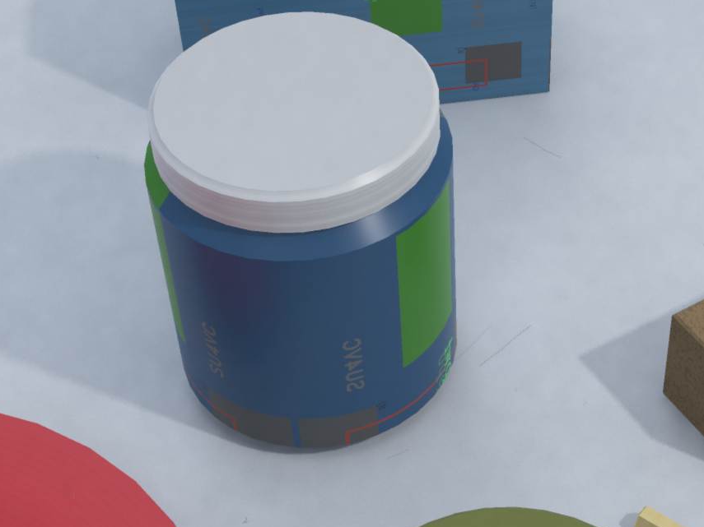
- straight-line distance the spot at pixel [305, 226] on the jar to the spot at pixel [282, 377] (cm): 5.7
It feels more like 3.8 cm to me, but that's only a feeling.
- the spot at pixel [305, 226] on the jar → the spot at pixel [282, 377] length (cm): 5.7
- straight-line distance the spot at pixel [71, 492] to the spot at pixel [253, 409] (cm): 5.7
